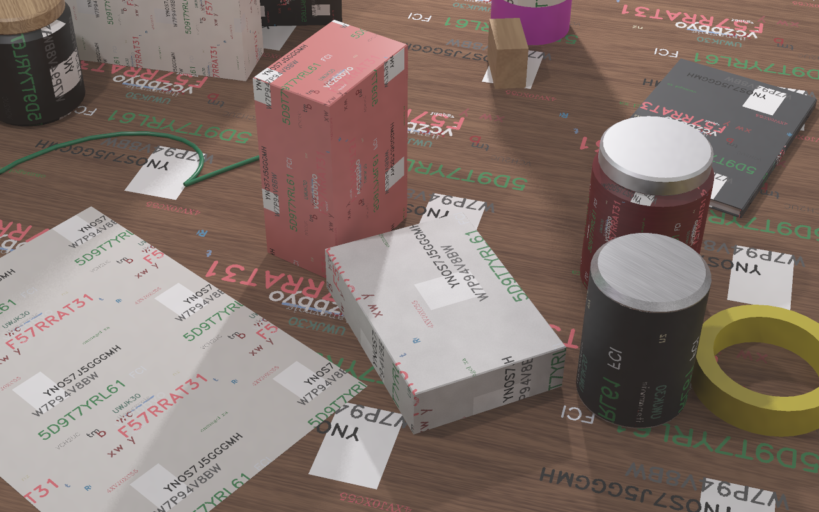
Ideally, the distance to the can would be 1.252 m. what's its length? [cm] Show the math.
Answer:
Depth ≈ 81.9 cm
Opposite edges: (620, 425), (658, 234)
Apparent size = √((658 − 620)² + (425 − 234)²) = 195 px
Focal length ≈ 1280 px
True size = depth × apparent size ÷ focal length = 81.9 × 195 ÷ 1280 = 12.5 cm
